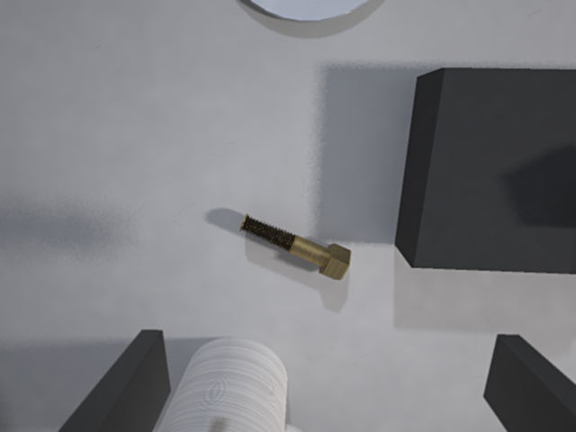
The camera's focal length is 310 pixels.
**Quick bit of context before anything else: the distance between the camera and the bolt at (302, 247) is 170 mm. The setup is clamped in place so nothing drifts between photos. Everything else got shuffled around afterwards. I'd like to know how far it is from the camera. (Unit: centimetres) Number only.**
17

